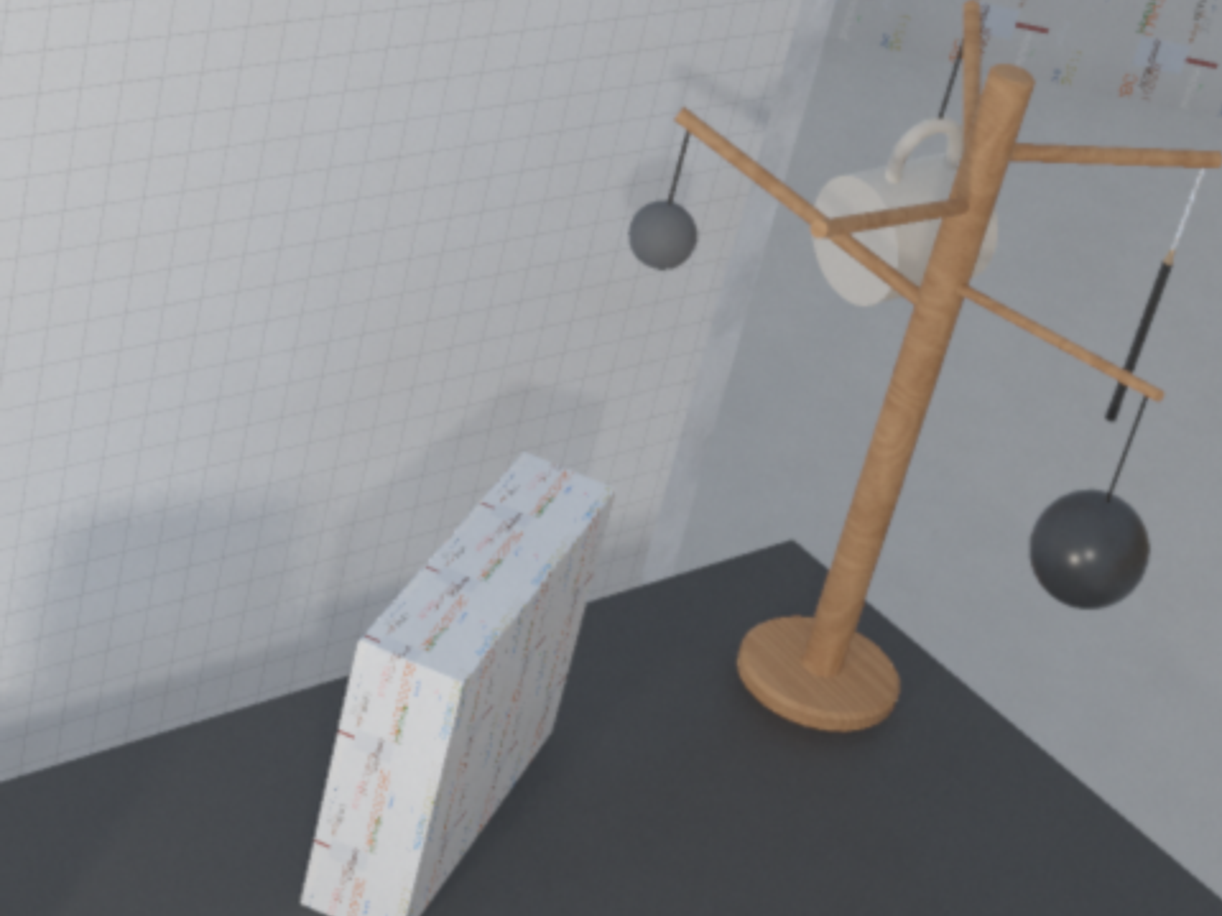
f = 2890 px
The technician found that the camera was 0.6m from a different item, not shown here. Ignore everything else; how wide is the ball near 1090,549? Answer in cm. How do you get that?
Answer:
Depth ≈ 156.5 cm
Endpoints: (1029, 549), (1149, 549)
Apparent span = 1149 - 1029 = 120 px
Actual span = depth * apparent span / focal length = 156.5 * 120 / 2890 = 6.5 cm
